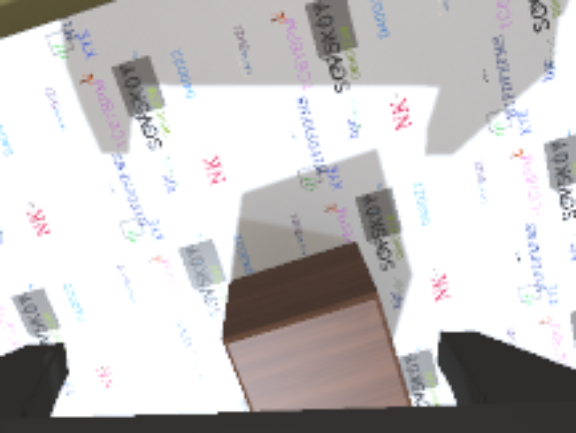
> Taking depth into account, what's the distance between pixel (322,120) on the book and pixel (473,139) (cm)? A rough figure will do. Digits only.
4
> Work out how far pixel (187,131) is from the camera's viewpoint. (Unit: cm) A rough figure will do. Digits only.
16
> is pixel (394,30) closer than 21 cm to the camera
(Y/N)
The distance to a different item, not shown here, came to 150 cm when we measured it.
Y
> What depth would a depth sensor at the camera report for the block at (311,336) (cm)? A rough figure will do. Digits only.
14
